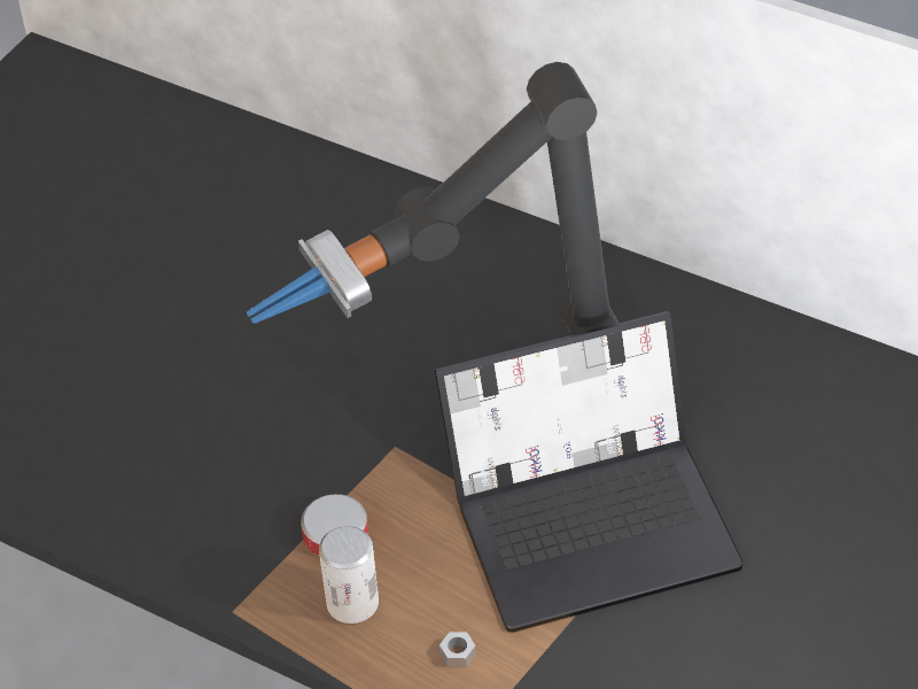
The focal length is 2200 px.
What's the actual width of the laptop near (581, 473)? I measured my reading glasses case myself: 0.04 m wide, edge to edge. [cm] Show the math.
Depth ≈ 290.3 cm
Edge pixels: (460, 504), (685, 443)
Size in pixels = √((685 − 460)² + (504 − 443)²) = 233 px
Physical size = depth × size in pixels / focal length = 290.3 × 233 / 2200 = 30.7 cm
